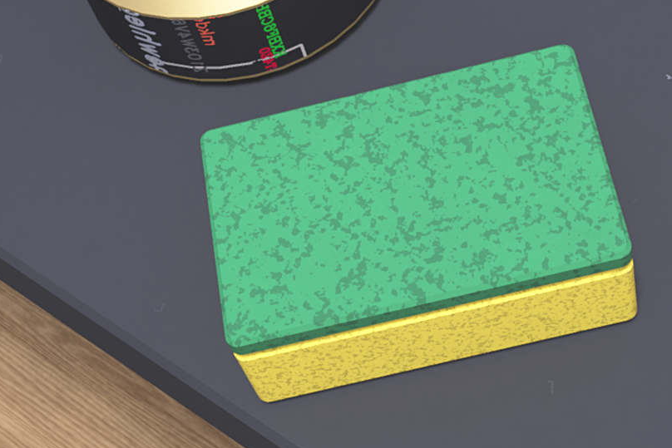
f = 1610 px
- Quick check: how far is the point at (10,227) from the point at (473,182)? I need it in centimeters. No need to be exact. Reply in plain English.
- Roughly 13 centimetres in a straight line.
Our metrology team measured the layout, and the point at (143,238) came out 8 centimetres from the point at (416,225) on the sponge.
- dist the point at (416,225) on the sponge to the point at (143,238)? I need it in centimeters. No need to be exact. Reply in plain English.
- 8 centimetres, as you mentioned.
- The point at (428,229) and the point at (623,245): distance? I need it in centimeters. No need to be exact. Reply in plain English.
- I get 4 centimetres.
